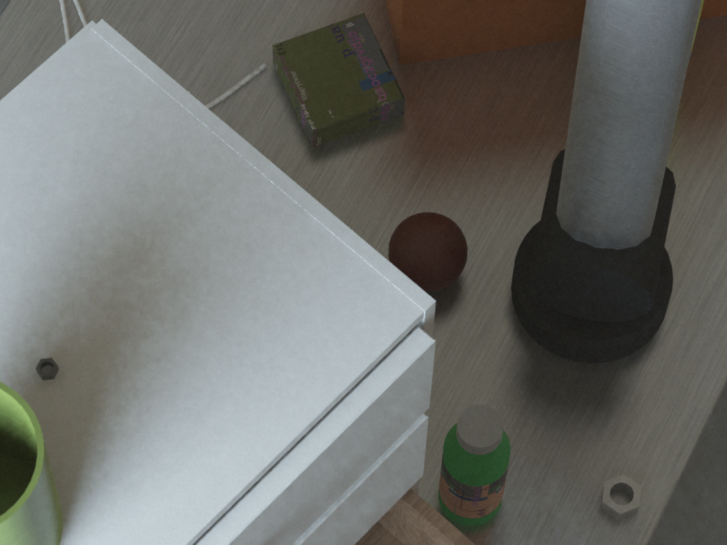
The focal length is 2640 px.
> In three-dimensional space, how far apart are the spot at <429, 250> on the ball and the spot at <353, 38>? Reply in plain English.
Roughly 20 centimeters in a straight line.
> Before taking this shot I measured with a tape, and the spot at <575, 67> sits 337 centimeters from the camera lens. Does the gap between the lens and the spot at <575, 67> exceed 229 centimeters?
Yes
